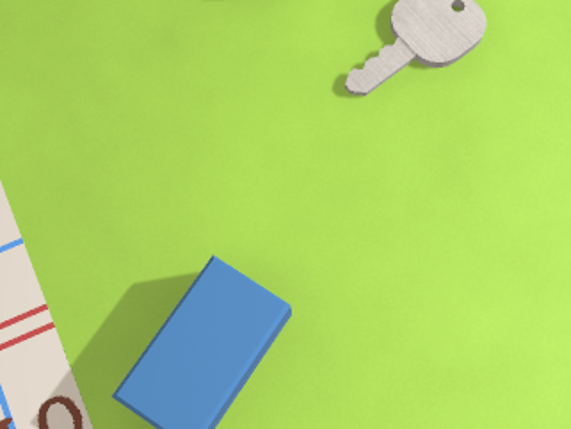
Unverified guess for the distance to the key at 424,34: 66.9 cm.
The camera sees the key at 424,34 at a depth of 21.2 cm.
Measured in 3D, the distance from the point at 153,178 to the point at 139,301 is 3.5 cm.
